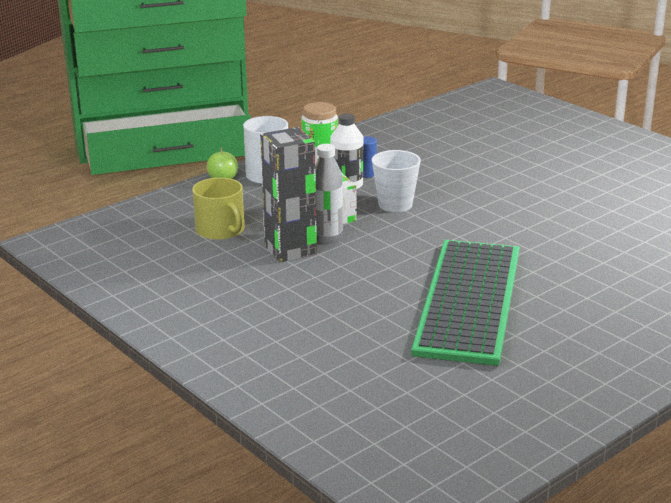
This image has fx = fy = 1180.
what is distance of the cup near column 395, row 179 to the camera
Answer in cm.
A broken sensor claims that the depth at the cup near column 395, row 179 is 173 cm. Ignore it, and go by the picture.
214 cm.
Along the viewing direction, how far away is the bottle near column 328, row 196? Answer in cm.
203 cm.
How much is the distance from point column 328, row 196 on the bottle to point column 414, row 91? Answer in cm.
269 cm.
